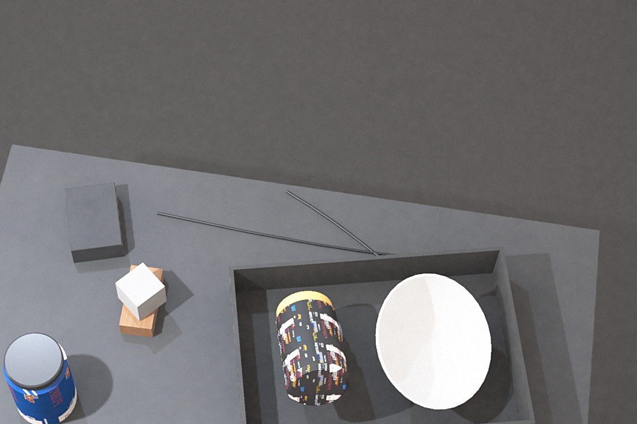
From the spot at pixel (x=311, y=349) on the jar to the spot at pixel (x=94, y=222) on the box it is 0.4 meters.
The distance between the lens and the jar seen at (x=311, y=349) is 1.84 meters.
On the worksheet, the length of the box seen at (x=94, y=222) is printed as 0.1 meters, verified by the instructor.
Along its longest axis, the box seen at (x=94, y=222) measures 0.1 meters.
